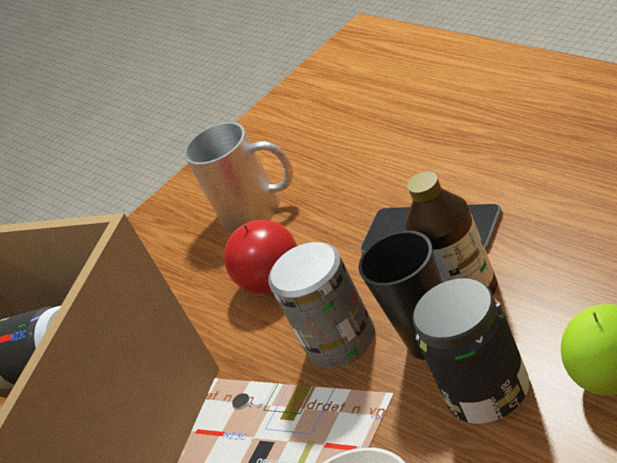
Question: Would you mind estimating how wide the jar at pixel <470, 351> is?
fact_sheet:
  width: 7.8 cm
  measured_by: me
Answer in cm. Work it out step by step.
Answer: True span ~ 7.8 cm (from the question)
Answer: 7.8 cm
